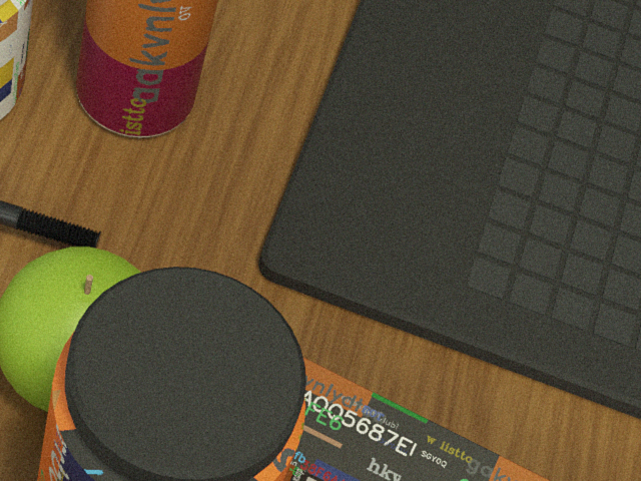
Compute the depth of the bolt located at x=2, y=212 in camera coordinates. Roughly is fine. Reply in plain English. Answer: Relative to the camera, the bolt located at x=2, y=212 sits at a depth of 73 cm.
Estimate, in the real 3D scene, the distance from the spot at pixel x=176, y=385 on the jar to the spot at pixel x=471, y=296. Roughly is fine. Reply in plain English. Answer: As the crow flies, the spot at pixel x=176, y=385 on the jar to the spot at pixel x=471, y=296 is 23 cm.
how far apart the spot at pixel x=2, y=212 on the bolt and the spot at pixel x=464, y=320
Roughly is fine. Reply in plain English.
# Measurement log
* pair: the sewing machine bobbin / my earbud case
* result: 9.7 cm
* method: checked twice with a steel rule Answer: The vector from the spot at pixel x=2, y=212 on the bolt to the spot at pixel x=464, y=320 has a length of 20 cm.
